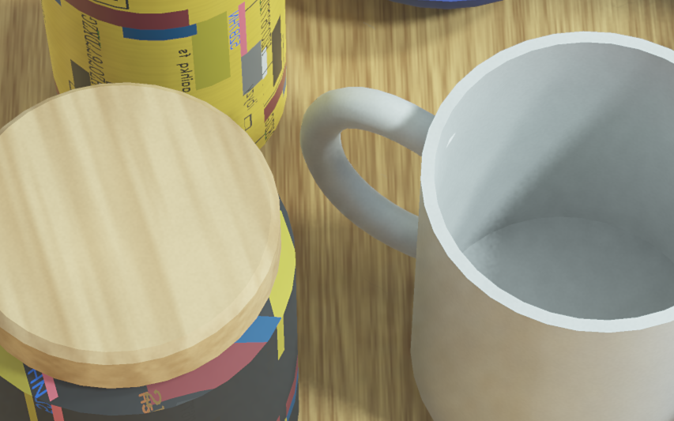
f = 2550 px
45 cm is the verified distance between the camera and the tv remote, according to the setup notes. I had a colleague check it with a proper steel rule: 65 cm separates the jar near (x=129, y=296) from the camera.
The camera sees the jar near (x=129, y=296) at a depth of 65 cm.
